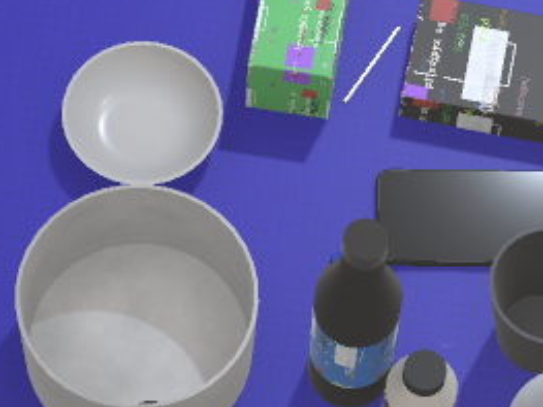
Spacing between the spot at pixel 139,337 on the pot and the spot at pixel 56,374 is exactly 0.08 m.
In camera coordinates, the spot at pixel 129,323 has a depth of 2.75 m.
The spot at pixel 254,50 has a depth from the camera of 2.78 m.
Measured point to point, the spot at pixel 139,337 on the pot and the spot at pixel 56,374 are 0.08 m apart.
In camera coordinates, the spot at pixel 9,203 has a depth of 2.8 m.
